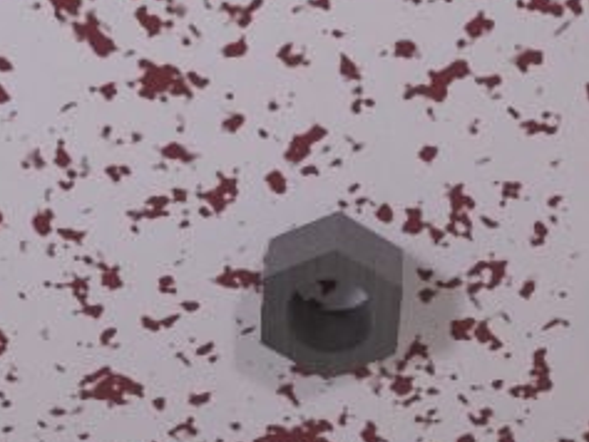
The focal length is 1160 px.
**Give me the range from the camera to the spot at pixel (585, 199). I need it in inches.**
10.6 inches.

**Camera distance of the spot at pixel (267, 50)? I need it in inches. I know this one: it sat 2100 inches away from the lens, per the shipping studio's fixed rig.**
About 10.1 inches, going by the photo. Is 2100 inches a typo?

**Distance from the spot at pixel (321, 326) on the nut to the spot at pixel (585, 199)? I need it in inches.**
Estimated: 2.8 inches.

